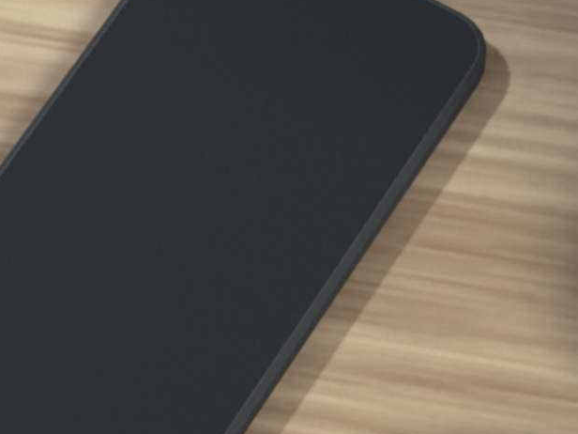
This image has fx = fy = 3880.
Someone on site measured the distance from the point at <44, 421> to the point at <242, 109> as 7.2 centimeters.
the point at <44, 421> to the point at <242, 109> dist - 7.2 centimeters
